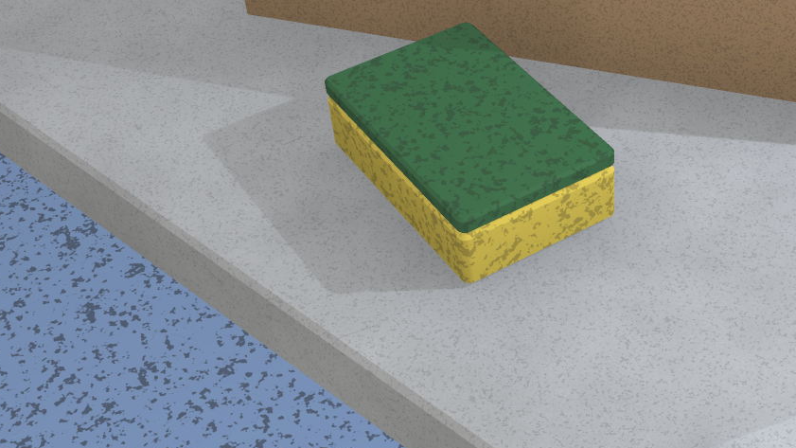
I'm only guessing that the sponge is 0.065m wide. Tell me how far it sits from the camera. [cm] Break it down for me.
True size ≈ 6.0 cm
Opposite edges: (398, 211), (538, 83)
Size in the image = sqrt((538 - 398)^2 + (211 - 83)^2) = 190 px
Focal length ≈ 1390 px
Depth = focal length * true size / size in the image = 1390 * 6.0 / 190 = 43.9 cm
